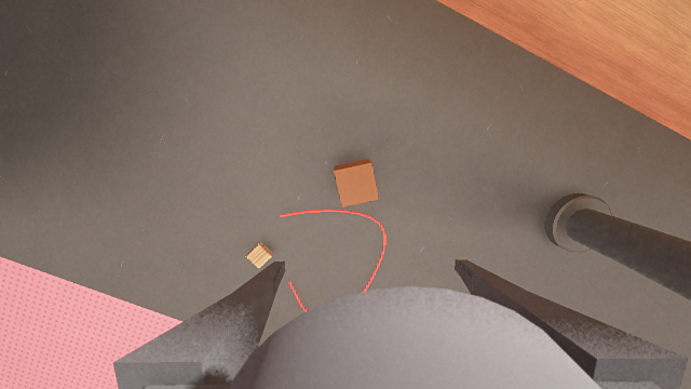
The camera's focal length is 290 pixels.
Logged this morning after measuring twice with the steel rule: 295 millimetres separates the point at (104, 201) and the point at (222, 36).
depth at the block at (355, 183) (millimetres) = 373
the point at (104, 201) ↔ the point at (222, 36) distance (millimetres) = 295
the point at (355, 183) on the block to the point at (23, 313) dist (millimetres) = 1644
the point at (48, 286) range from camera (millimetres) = 1154
